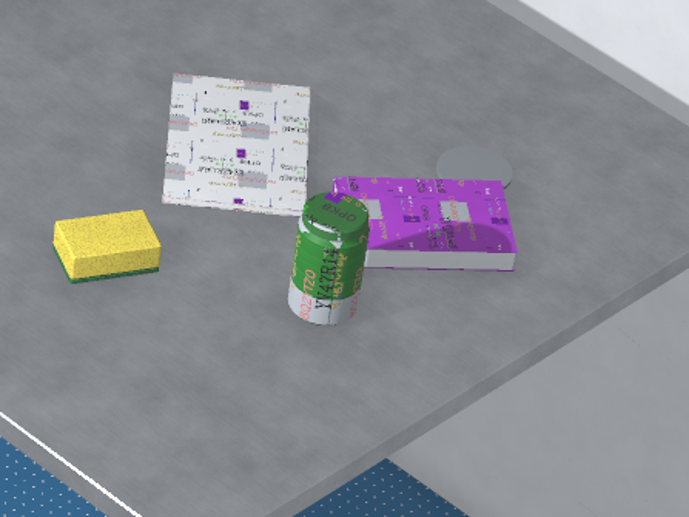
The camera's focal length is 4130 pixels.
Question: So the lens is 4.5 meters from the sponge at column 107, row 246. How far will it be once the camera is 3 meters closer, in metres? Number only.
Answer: 1.5

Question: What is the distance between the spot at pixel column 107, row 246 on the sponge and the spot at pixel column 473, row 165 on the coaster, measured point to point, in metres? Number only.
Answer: 0.5

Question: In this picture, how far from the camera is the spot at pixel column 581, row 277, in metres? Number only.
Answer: 4.6

